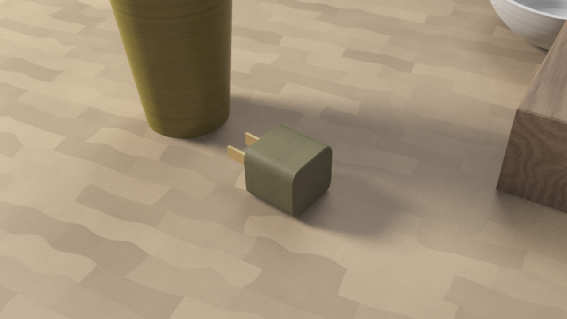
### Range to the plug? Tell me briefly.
Approximately 265 millimeters.

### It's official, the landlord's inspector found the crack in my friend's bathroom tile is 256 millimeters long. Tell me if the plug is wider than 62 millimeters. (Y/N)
N

